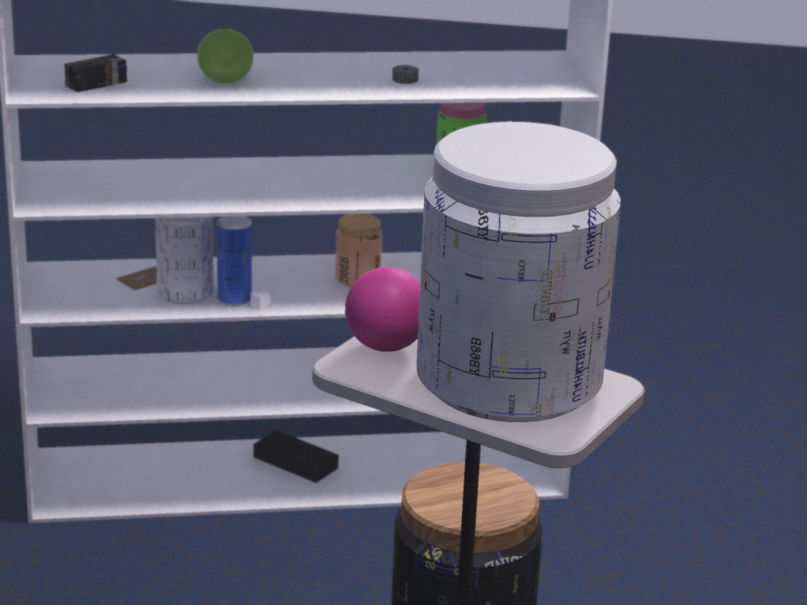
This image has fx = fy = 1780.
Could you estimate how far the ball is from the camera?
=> 815 mm.
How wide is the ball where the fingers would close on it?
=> 34 mm.
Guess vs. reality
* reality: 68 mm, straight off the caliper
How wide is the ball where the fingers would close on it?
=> 68 mm.
